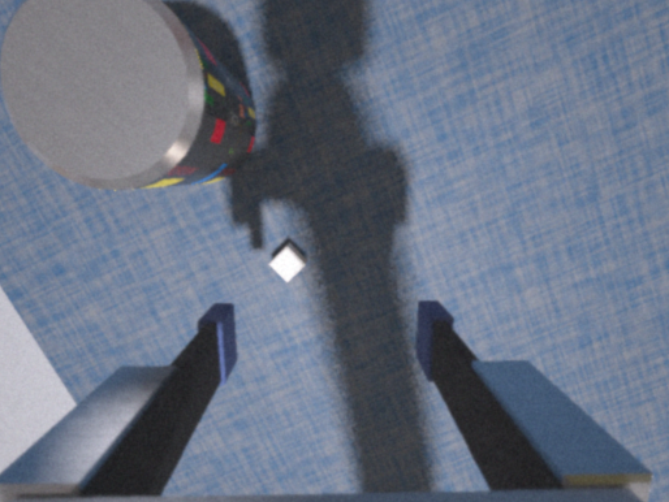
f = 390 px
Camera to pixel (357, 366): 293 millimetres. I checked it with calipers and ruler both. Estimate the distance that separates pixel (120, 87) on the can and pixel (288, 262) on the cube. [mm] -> 141 millimetres
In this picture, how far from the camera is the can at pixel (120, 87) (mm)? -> That's 146 millimetres.
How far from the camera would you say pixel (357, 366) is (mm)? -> Depth: 293 millimetres.
